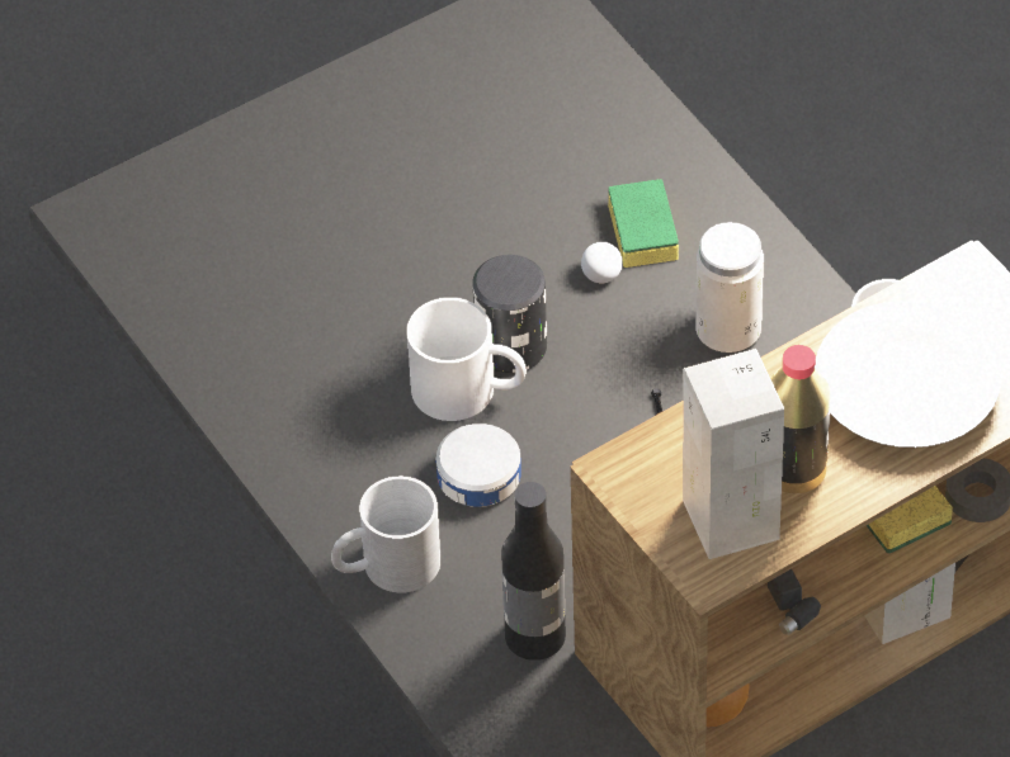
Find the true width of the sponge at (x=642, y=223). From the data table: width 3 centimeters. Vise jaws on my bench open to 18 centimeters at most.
3 centimeters
